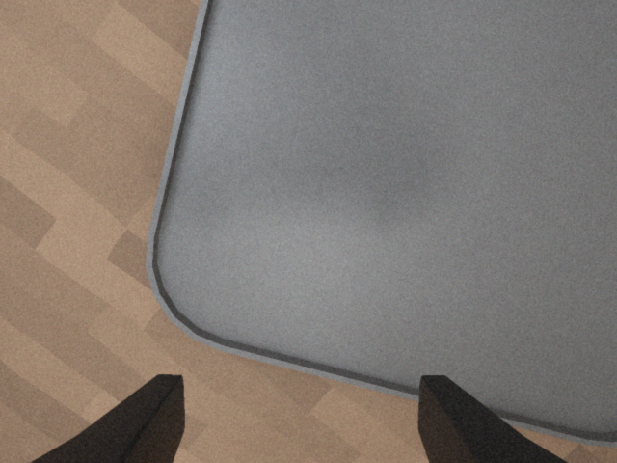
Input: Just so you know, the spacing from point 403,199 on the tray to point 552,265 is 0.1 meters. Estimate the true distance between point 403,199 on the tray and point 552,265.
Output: 0.1 meters.
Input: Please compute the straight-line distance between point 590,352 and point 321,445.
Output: About 0.18 meters.
